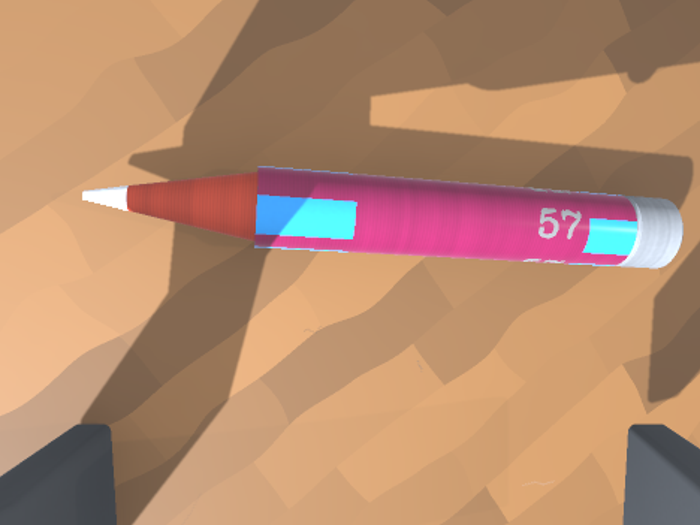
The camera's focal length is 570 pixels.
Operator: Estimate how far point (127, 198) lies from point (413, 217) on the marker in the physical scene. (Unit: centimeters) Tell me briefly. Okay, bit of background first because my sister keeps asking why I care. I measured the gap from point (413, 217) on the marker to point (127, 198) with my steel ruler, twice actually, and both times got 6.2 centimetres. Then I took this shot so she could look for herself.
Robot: It comes to 6.2 centimetres.
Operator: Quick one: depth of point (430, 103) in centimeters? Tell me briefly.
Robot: That's 14.6 centimetres.
